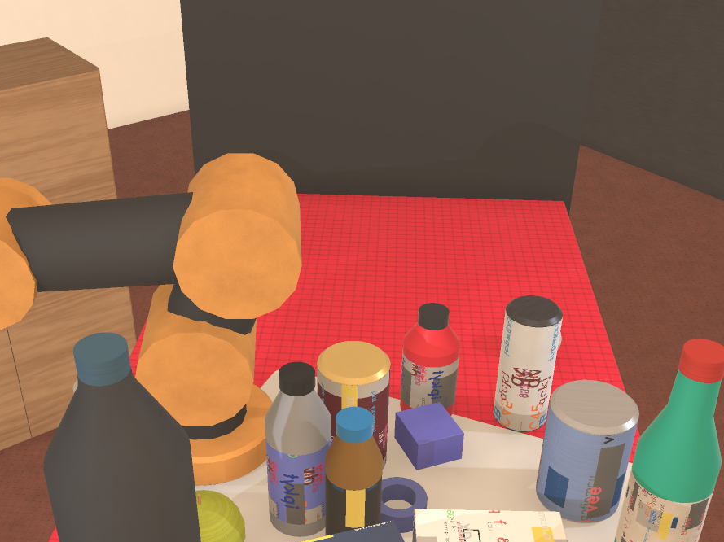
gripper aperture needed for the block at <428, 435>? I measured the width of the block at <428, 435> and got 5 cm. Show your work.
Physical span ≈ 5.0 cm (your figure)
So the width is 5.0 cm.
